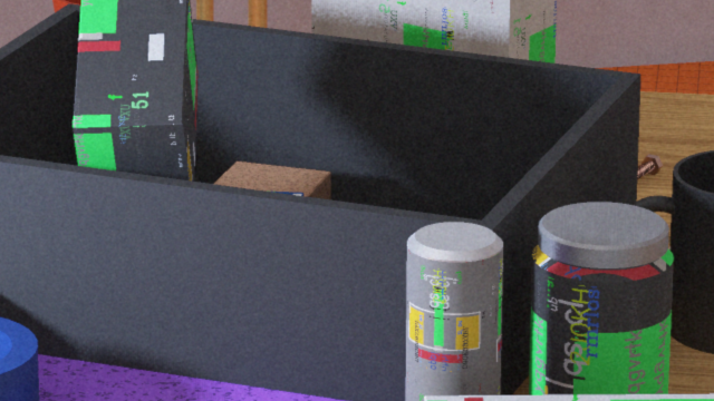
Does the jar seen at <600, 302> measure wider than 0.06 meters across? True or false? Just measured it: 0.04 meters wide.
False.
